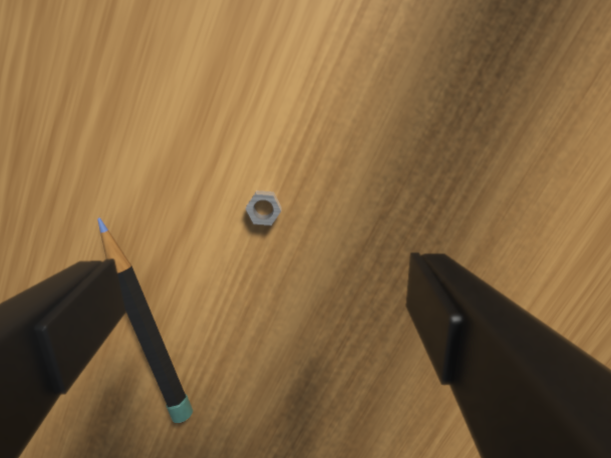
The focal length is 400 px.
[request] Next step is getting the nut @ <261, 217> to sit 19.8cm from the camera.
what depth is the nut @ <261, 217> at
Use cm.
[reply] 16.8
